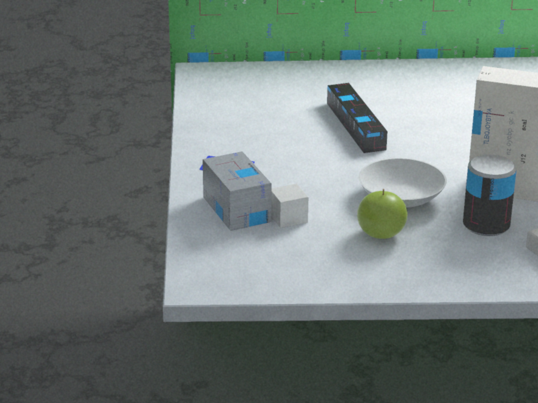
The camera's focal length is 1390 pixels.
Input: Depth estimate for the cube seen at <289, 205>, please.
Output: It's roughly 2.2 m from the lens.
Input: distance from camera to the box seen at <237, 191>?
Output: I'd say 2.18 m.
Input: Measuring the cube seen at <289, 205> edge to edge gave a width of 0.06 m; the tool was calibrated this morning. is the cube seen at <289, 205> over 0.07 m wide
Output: no
